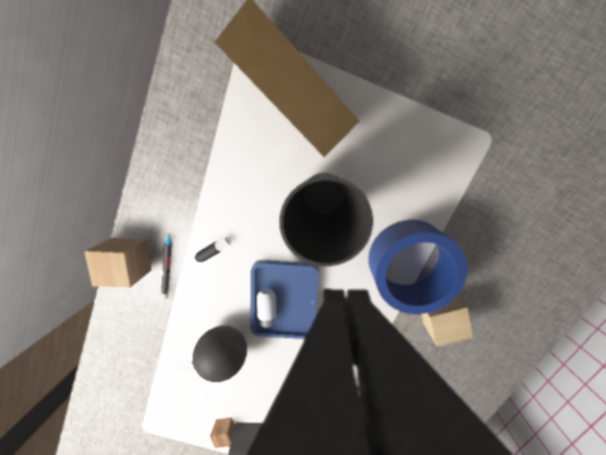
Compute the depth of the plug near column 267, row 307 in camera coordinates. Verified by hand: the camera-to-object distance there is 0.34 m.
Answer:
0.34 m.
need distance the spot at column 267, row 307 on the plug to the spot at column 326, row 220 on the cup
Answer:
About 0.13 m.
